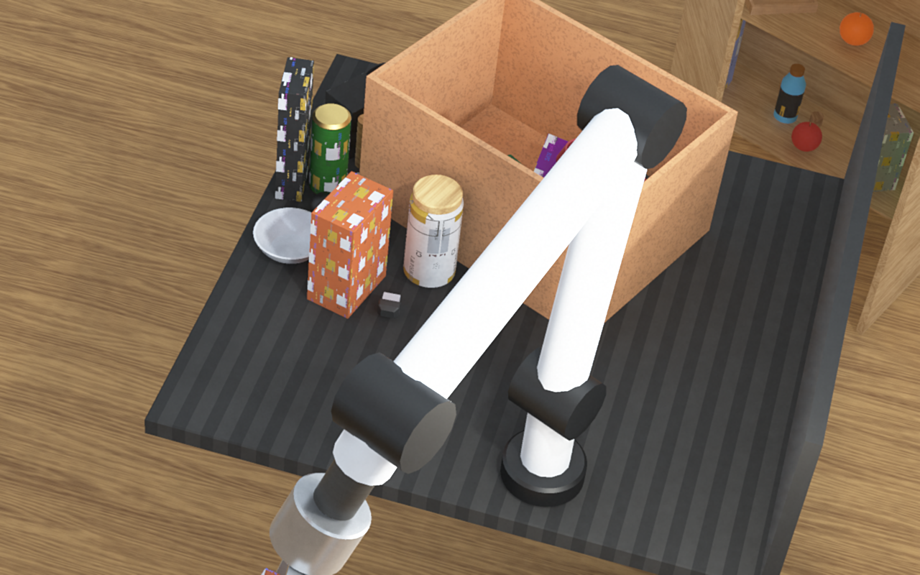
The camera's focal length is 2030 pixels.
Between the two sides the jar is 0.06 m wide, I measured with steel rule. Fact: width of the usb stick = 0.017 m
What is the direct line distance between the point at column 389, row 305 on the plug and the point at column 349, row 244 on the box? Approx. 0.11 m
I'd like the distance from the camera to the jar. Approx. 2.34 m
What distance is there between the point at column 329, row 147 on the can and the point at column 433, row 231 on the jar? Approx. 0.19 m
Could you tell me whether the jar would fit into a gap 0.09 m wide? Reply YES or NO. YES
